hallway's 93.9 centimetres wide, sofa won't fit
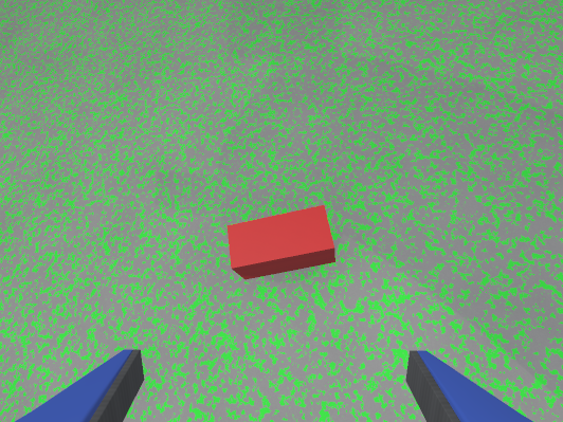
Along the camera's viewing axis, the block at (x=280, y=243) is 17.7 centimetres out.
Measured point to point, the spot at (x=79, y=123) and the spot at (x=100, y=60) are 7.5 centimetres apart.
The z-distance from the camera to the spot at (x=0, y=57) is 34.4 centimetres.
